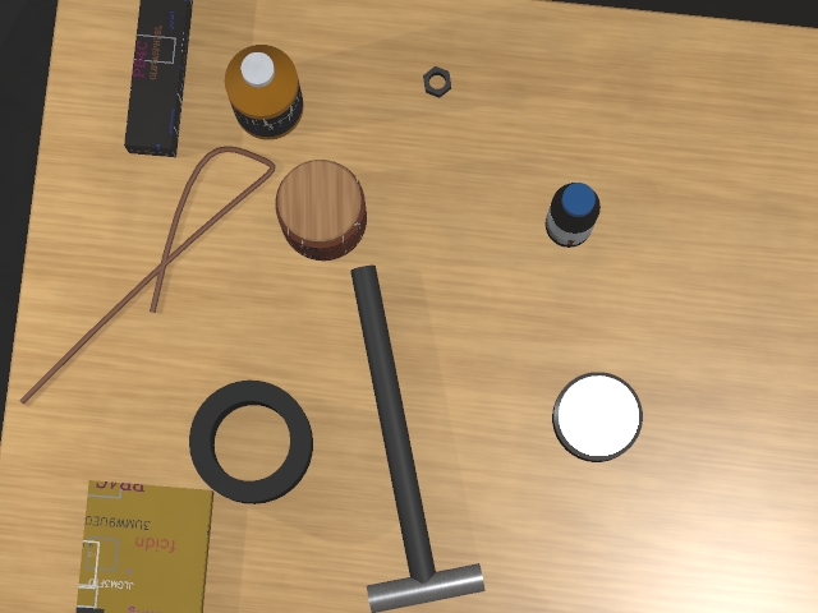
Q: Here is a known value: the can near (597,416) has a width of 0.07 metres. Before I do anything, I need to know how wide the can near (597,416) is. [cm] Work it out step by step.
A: Actual span = 7.0 cm (as stated)
There's nothing to calculate: the width is 7.0 cm.
